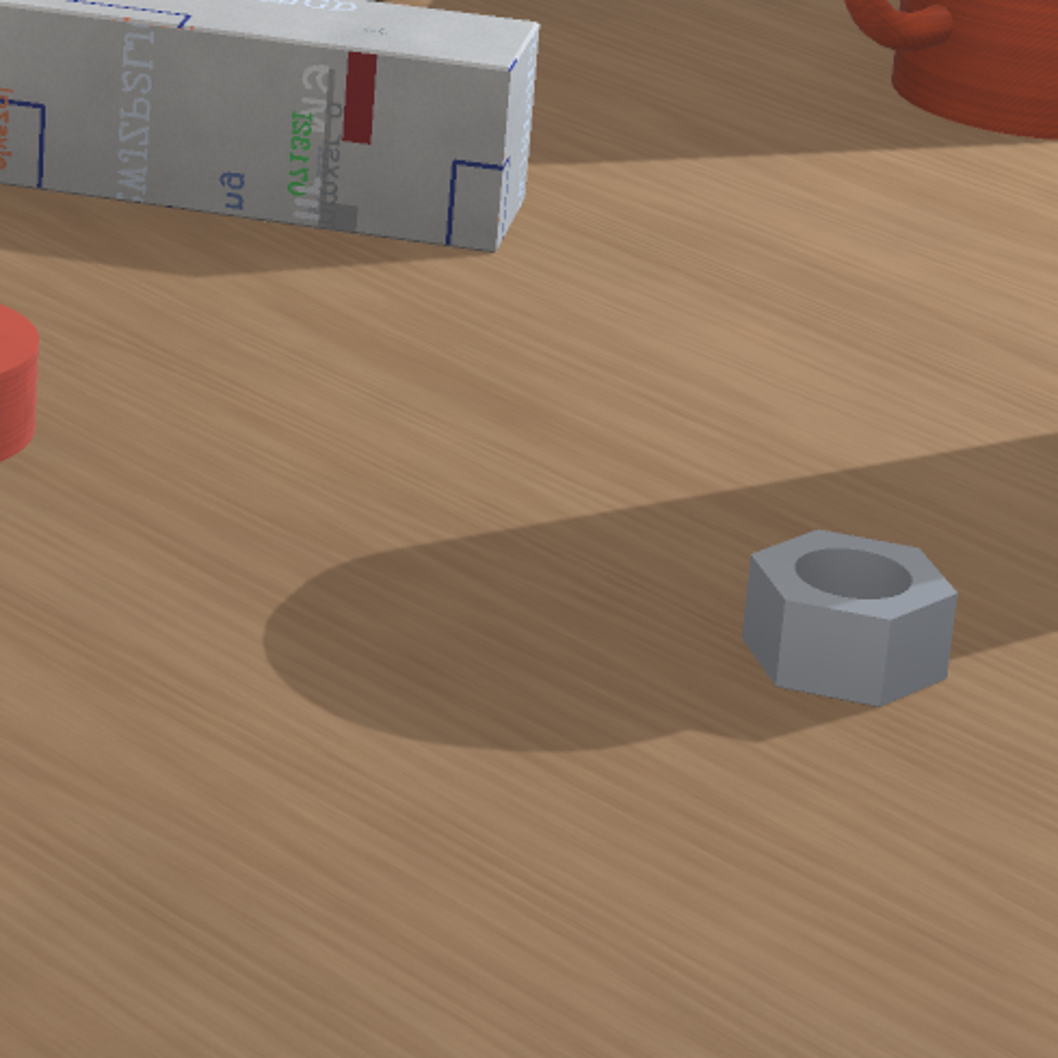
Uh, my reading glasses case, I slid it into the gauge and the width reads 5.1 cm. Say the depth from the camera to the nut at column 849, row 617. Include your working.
Physical size ≈ 3.6 cm
Edge pixels: (747, 599), (949, 636)
Size in pixels = √((949 − 747)² + (636 − 599)²) = 205 px
Focal length ≈ 3850 px
Depth = focal length × physical size / size in pixels = 3850 × 3.6 / 205 = 67.6 cm
